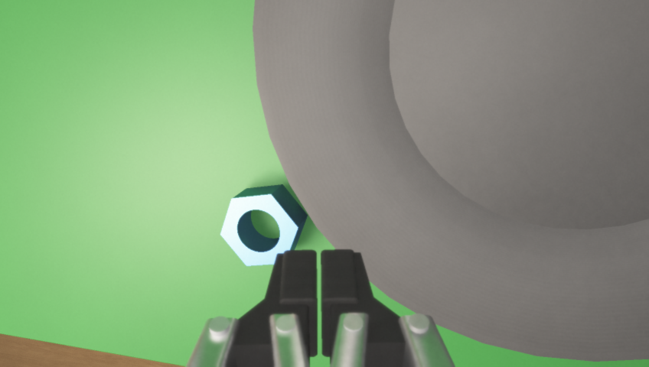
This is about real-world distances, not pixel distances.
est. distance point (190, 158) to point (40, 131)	8.4 cm
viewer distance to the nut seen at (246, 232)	22.3 cm
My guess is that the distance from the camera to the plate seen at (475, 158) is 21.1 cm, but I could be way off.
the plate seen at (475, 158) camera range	19.6 cm
